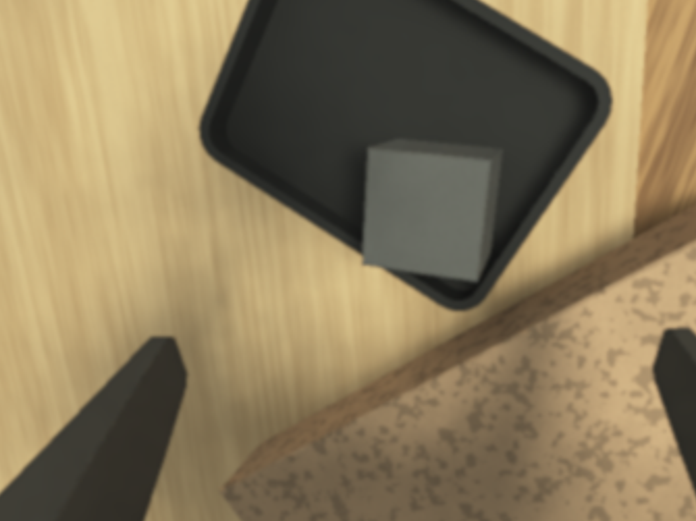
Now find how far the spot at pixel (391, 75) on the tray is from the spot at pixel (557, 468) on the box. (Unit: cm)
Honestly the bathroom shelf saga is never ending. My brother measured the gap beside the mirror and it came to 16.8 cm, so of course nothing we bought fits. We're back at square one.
approximately 12.8 cm
